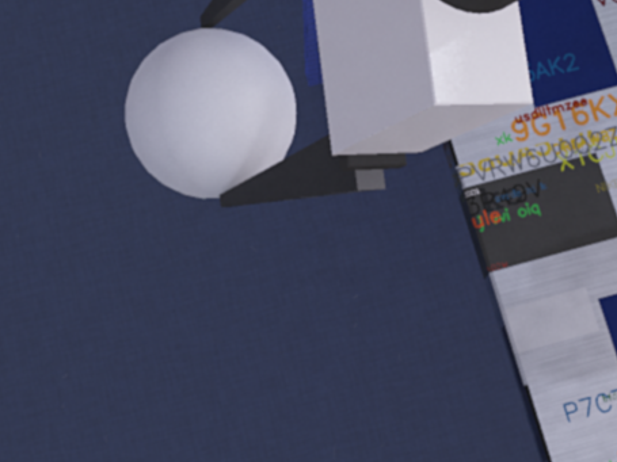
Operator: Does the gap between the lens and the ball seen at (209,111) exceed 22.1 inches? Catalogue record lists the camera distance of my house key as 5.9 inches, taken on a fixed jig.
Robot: no
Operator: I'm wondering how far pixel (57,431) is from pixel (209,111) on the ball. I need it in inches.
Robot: 47.7 inches
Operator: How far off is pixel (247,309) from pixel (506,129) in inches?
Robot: 33.7 inches
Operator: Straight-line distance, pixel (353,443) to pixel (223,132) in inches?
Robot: 46.3 inches
